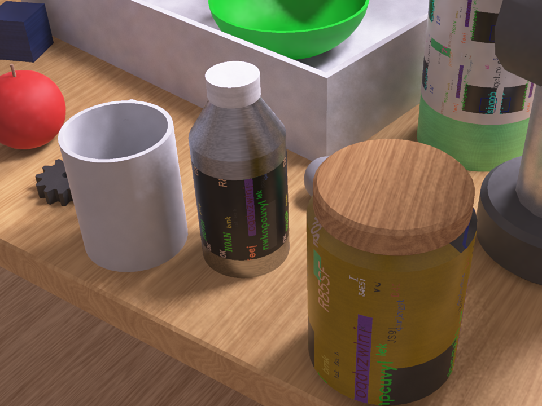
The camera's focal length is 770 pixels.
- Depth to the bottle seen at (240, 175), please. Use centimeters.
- 43 centimetres
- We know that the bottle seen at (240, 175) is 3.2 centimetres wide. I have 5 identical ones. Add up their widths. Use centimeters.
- 16 centimetres
